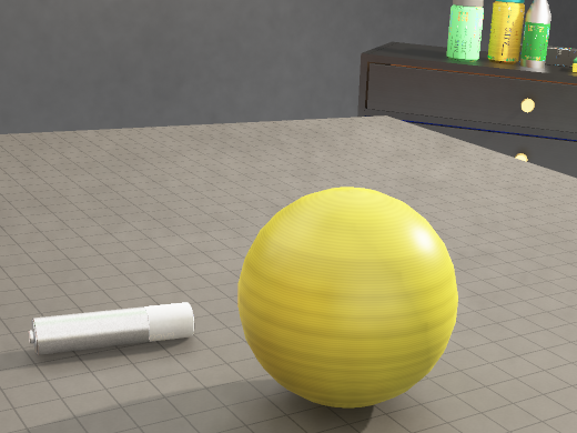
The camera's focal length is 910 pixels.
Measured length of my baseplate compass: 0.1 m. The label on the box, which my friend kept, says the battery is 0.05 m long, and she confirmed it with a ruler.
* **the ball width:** 0.06 m
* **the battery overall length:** 0.05 m
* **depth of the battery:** 0.288 m
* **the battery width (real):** 0.011 m
